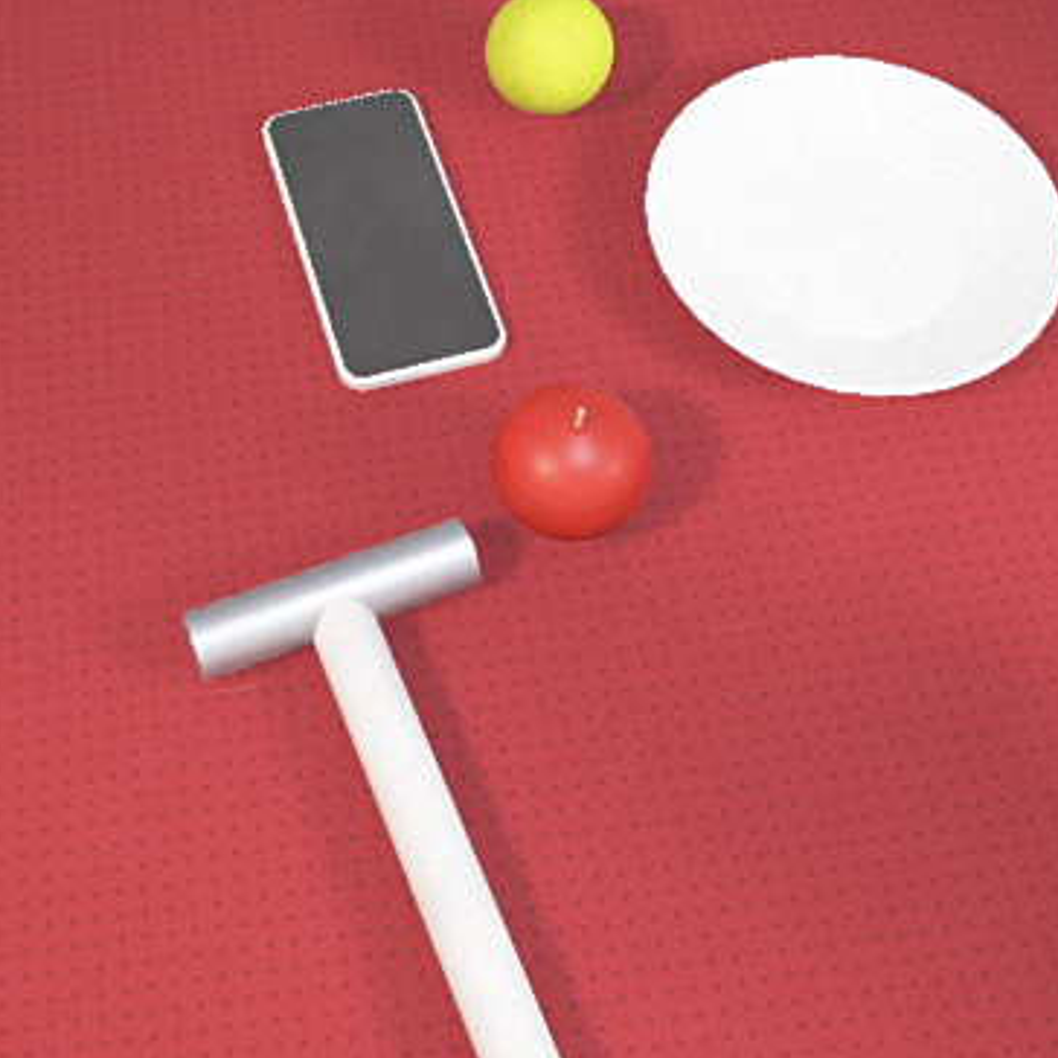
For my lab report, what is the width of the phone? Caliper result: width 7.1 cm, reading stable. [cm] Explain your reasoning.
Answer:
True size = 7.1 cm (your figure)
There's nothing to calculate: the width is 7.1 cm.
